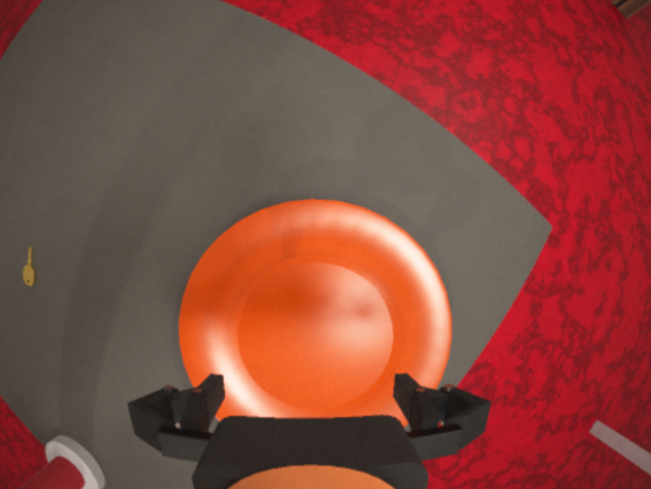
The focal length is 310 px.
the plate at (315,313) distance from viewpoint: 9.6 inches
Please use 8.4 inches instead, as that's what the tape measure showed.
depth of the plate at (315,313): 8.4 inches
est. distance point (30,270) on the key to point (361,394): 12.6 inches
